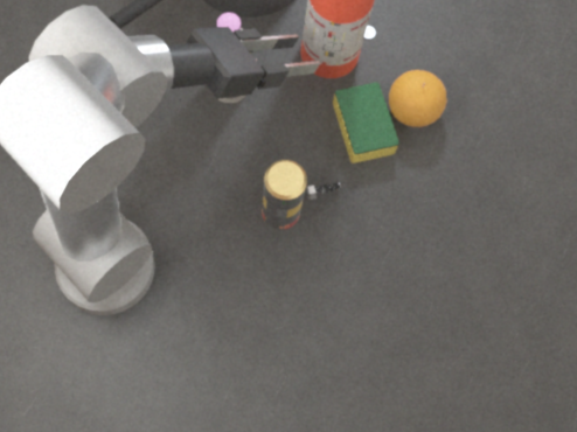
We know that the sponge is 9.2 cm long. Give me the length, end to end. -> 9.2 cm.
